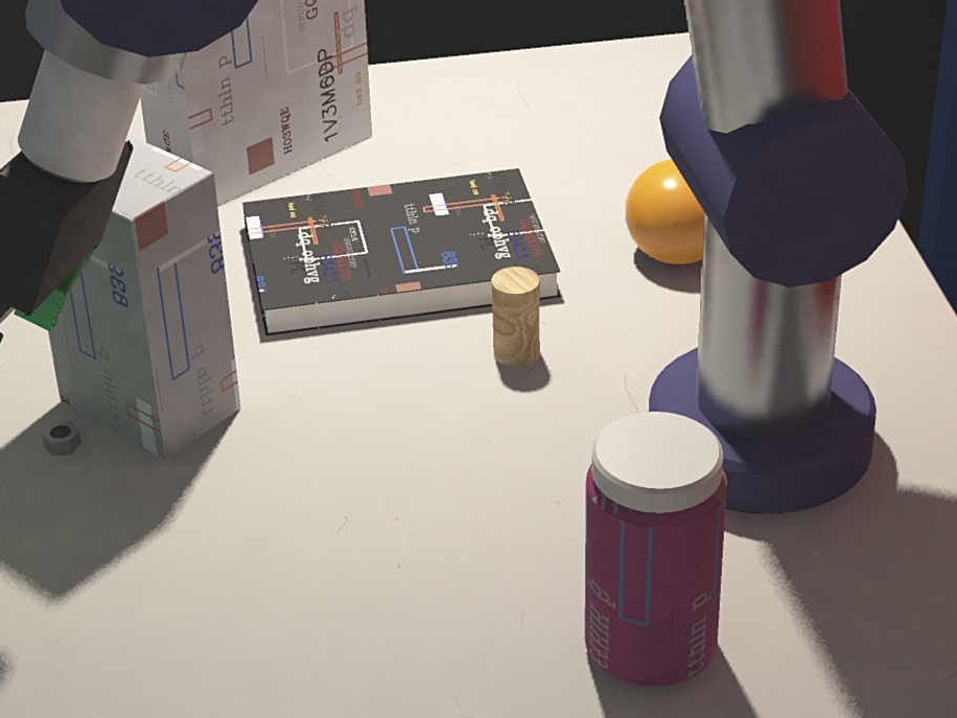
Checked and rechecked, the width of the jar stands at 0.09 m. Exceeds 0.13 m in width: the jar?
no
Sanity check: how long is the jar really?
It's 0.19 m long.
